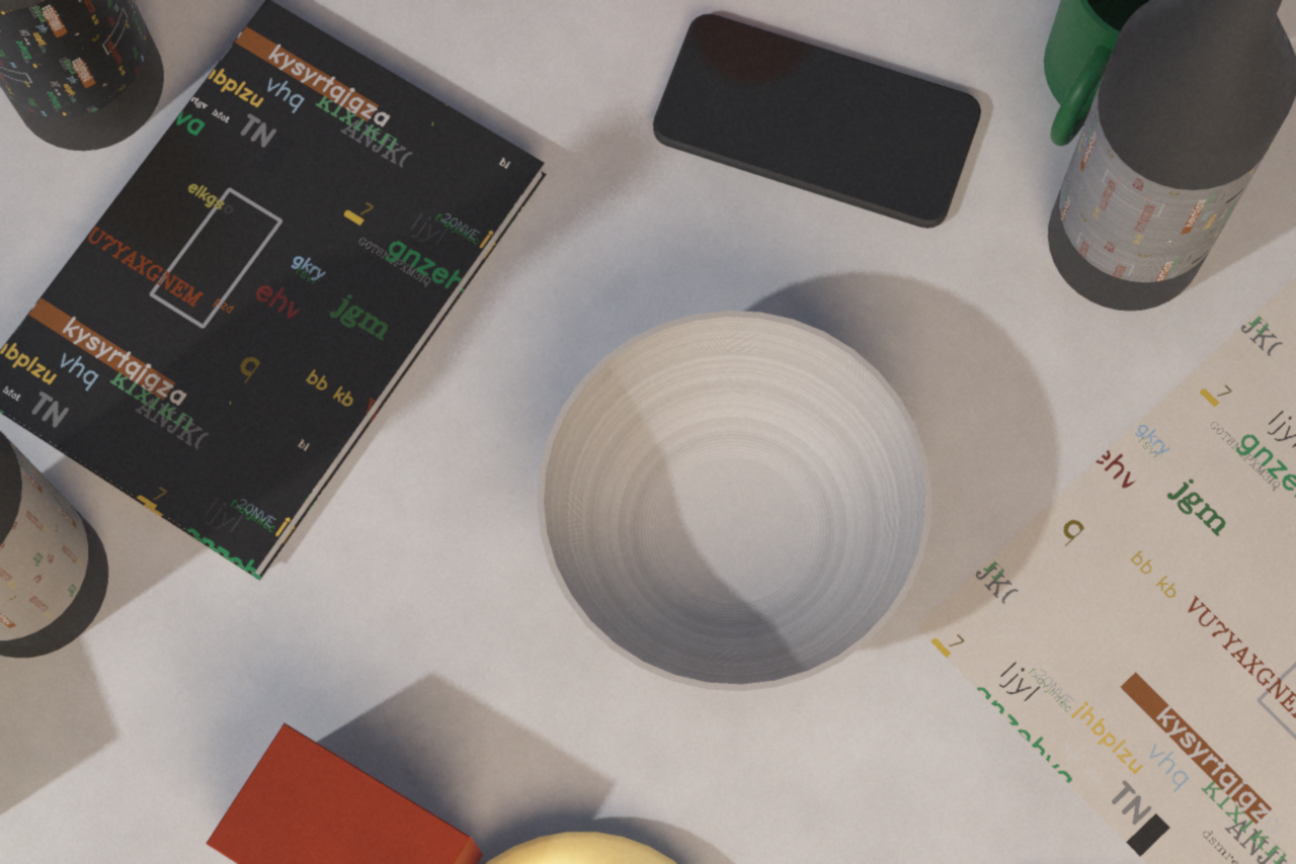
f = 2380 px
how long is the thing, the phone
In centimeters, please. Probably 15.1 cm.
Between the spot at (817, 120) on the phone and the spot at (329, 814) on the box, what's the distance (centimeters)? ~41.3 cm
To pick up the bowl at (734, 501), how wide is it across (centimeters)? Around 17.4 cm, I'd say.
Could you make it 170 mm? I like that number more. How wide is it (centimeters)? That'd be about 17.4 cm.
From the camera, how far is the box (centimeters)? I'd estimate 101.3 cm.
